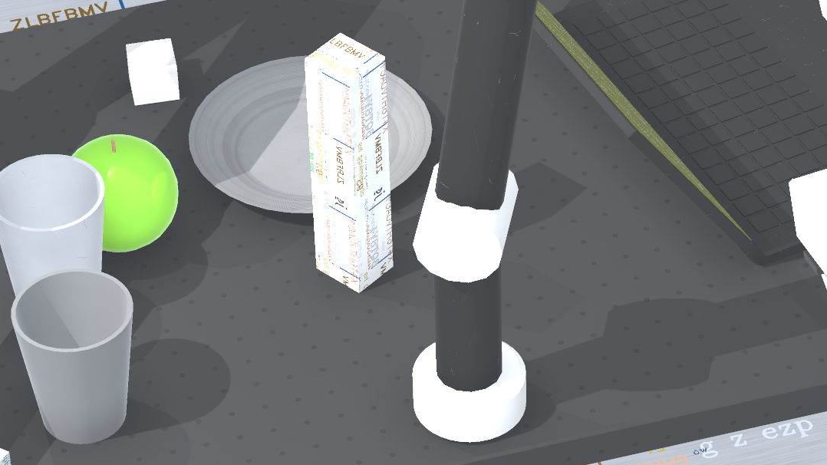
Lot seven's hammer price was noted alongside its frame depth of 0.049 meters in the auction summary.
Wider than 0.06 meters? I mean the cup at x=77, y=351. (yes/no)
Yes

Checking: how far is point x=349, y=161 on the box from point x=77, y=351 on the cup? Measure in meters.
~0.23 meters

